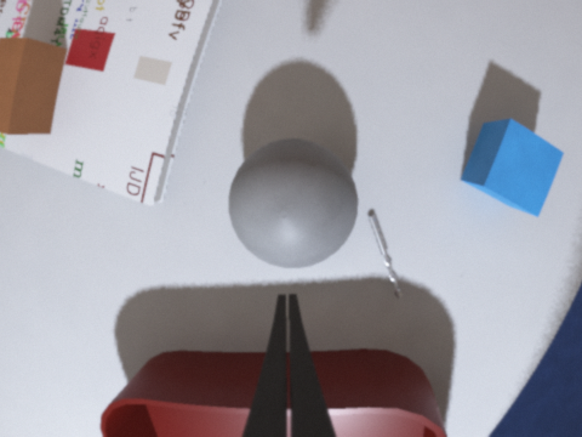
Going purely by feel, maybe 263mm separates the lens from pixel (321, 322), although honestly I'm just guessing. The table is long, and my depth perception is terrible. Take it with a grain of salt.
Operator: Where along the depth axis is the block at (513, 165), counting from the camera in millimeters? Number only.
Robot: 163
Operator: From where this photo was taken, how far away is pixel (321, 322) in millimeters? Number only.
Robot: 234
